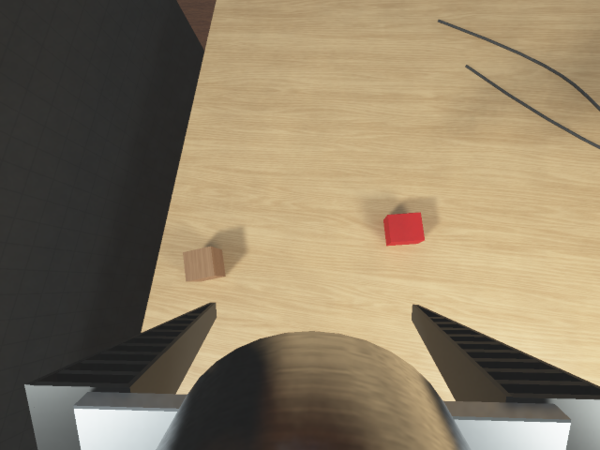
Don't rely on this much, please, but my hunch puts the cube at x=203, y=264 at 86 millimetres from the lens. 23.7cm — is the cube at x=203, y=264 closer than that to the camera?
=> no
